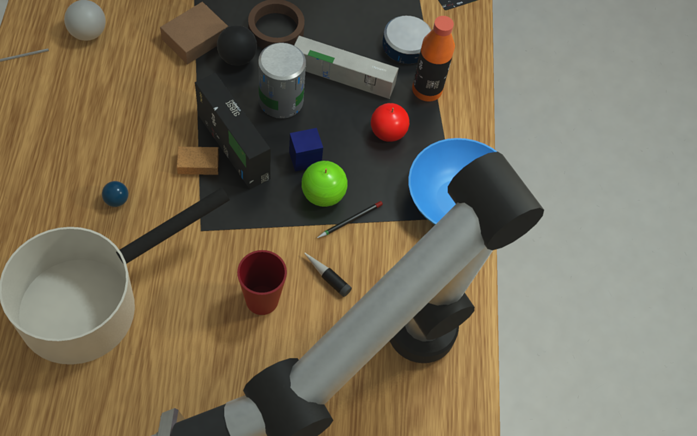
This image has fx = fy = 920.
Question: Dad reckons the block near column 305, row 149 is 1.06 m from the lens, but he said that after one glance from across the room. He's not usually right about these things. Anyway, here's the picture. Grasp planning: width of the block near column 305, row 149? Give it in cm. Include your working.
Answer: Distance ≈ 144.2 cm
Endpoints: (289, 153), (322, 146)
Size in the image = √((322 − 289)² + (153 − 146)²) = 34 px
Actual size = distance × size in the image / focal length = 144.2 × 34 / 920 = 5.3 cm
